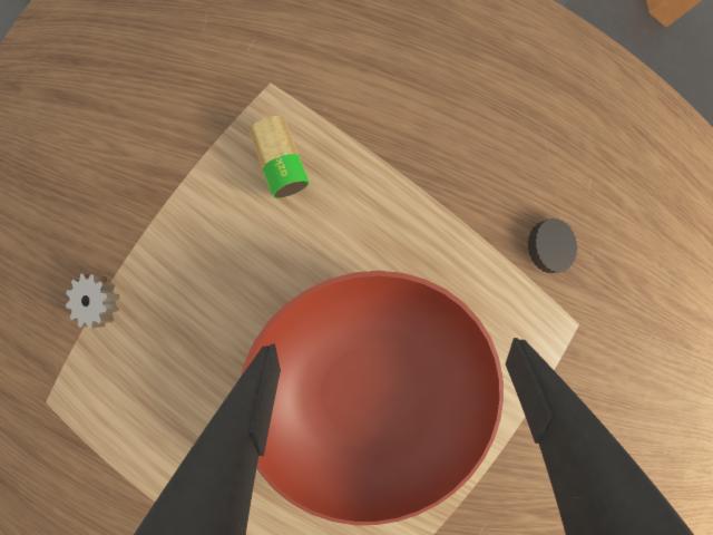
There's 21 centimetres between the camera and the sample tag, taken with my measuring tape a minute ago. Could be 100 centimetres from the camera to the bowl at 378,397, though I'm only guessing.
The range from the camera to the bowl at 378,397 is 23.8 centimetres.
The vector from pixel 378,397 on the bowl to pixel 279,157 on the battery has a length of 16.9 centimetres.
